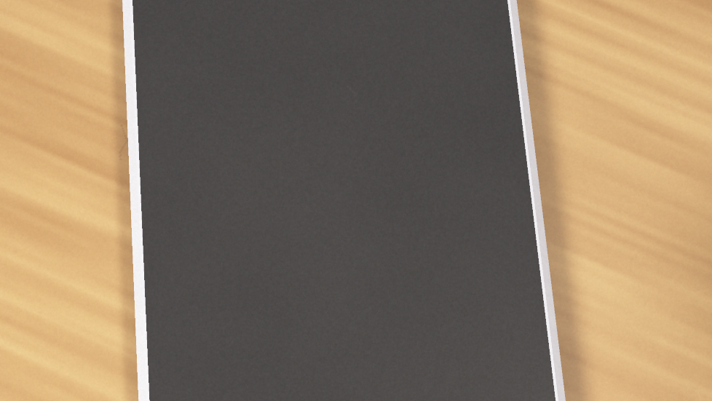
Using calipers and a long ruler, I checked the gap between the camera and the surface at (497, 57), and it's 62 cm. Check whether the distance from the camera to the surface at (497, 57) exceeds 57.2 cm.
yes

